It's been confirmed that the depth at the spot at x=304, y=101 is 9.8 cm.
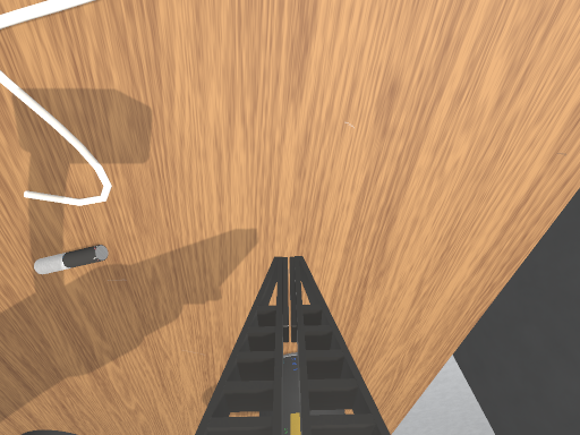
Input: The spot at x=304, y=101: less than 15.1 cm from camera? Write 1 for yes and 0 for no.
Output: 1
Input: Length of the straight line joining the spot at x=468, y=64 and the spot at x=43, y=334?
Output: around 26.1 cm
